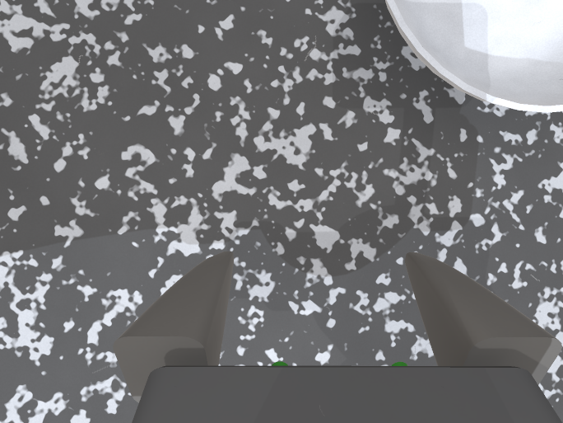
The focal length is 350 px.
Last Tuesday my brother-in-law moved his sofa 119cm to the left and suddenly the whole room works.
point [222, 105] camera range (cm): 19
